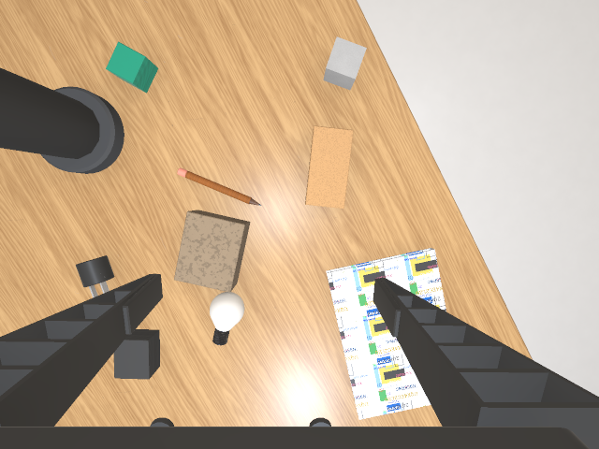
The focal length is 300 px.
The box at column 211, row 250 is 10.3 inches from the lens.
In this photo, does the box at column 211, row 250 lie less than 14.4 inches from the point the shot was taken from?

yep

